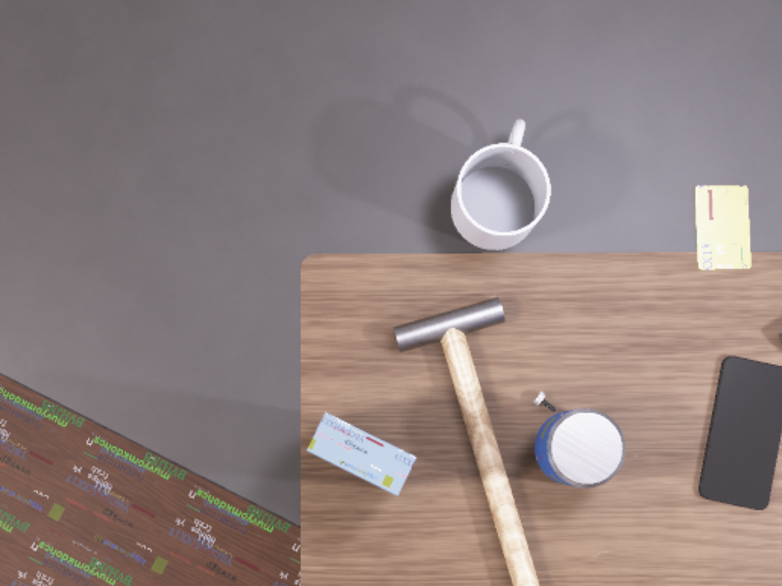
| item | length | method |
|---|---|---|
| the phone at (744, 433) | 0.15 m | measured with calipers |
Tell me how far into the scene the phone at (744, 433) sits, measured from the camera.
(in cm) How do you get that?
Actual size ≈ 15.0 cm, as given
Edges: (731, 505), (758, 361)
Apparent size = sqrt((758 - 731)^2 + (505 - 361)^2) = 147 px
Focal length ≈ 1510 px
Distance = focal length * actual size / apparent size = 1510 * 15.0 / 147 = 154.1 cm
